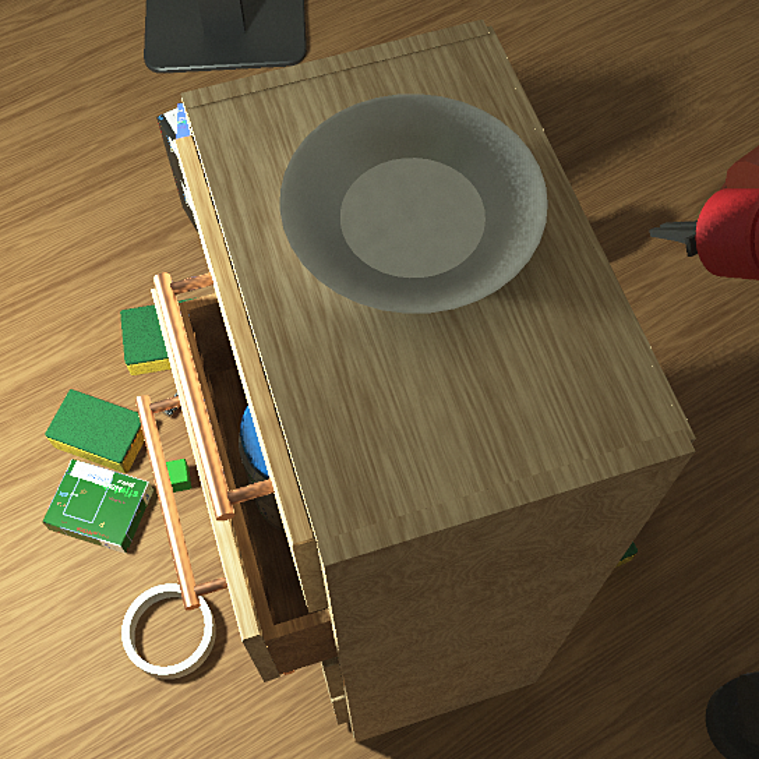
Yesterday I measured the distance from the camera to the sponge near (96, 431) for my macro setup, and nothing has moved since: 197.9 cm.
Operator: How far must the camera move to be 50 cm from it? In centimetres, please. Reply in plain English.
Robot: That comes to 147.9 cm.
